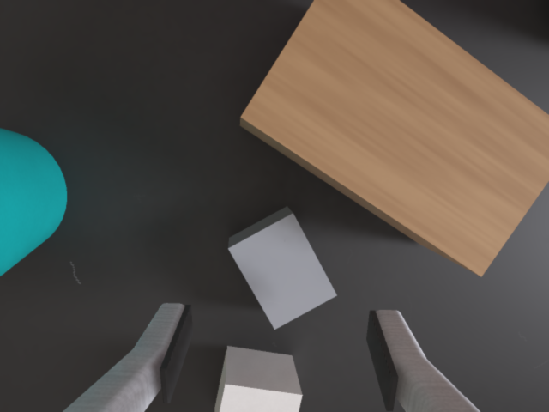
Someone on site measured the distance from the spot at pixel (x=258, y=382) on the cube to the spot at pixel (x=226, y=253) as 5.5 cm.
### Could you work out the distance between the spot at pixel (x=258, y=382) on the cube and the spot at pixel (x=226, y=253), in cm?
5.5

